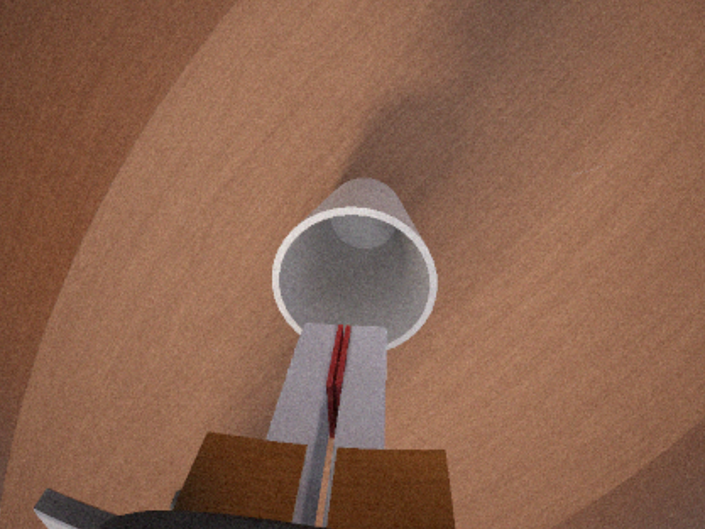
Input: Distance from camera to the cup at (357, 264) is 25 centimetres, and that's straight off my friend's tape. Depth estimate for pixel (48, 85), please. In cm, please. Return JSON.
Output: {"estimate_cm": 101.6}
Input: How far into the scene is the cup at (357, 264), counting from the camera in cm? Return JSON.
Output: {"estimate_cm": 25}
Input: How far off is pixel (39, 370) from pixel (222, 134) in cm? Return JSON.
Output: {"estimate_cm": 33.8}
